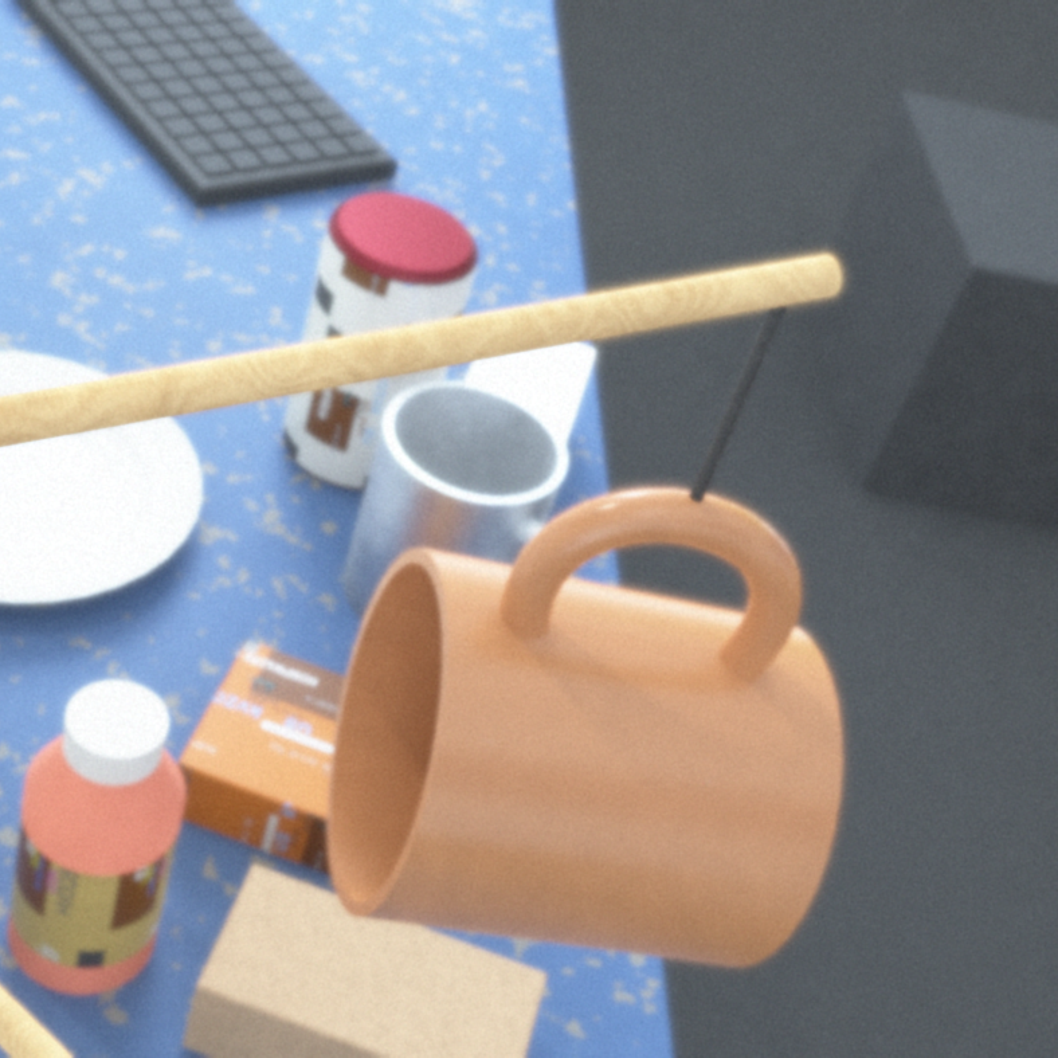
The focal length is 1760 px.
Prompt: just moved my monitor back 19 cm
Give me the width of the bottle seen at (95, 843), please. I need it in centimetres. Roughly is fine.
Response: Probably around 5 cm.

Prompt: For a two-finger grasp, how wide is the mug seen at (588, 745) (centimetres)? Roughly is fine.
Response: It measures about 11 cm.

